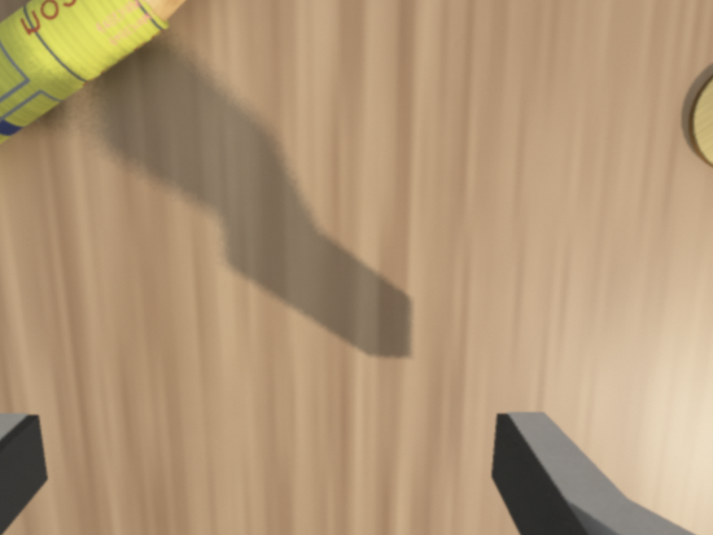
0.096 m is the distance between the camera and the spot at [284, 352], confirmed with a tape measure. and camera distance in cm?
9.6cm

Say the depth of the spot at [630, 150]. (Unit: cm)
9.1cm

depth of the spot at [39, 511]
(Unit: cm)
10.1cm

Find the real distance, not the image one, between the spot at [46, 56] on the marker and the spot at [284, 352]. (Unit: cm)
5.9cm

